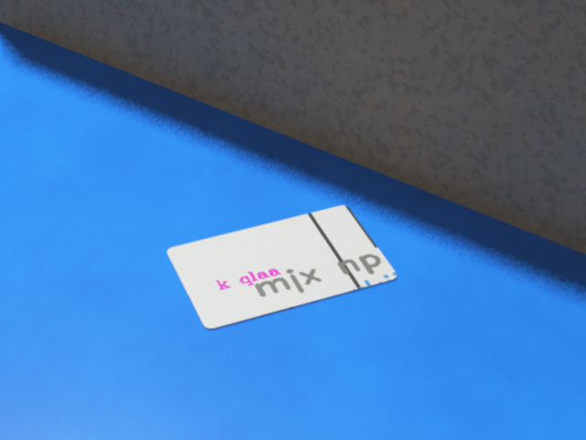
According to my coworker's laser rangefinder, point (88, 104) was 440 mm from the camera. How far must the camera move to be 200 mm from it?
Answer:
240 mm
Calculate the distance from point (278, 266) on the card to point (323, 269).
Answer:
14 mm
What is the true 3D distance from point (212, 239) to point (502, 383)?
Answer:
103 mm
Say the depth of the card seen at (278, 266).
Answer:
370 mm
